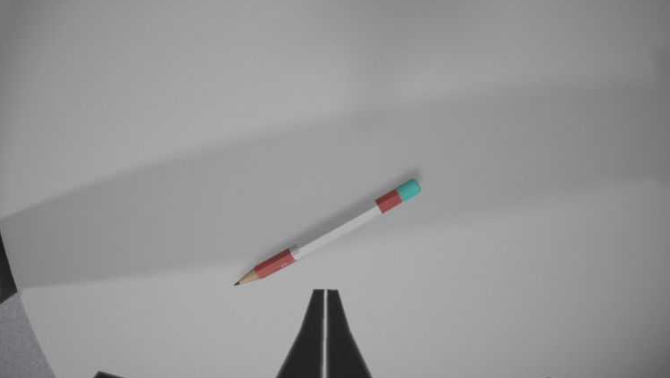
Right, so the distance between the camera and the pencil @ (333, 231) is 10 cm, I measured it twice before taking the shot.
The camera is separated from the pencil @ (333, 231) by 10 cm.
